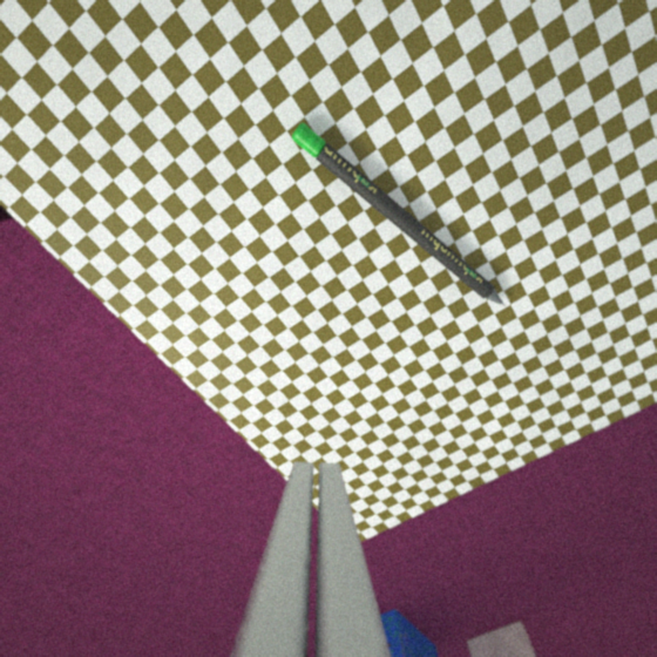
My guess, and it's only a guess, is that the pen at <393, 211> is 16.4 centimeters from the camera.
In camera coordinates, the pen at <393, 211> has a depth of 19.5 centimeters.
